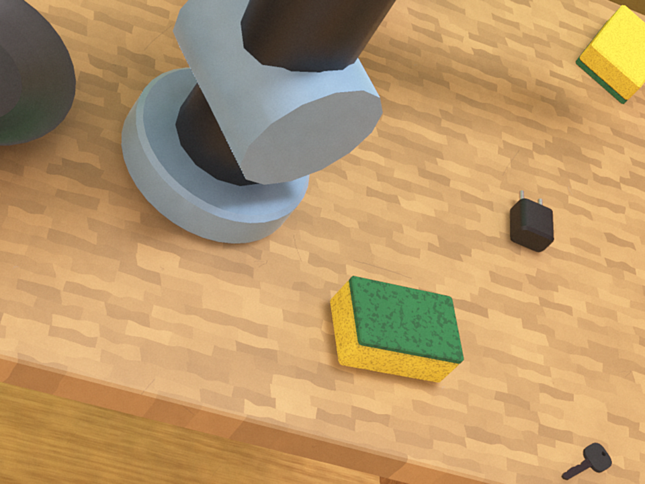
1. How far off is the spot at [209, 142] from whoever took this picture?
1099 mm.
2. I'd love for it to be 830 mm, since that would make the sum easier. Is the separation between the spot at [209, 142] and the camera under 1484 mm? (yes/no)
Yes.
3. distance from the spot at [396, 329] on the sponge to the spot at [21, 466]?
1038 mm.
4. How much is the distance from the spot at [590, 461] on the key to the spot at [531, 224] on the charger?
209 mm.
